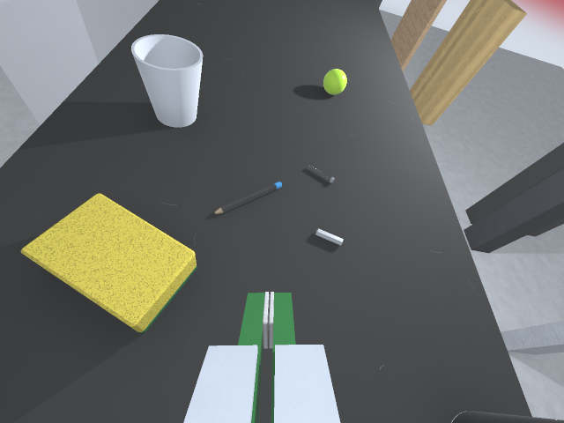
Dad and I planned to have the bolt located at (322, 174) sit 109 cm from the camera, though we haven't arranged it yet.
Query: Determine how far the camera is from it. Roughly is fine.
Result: About 34 cm.
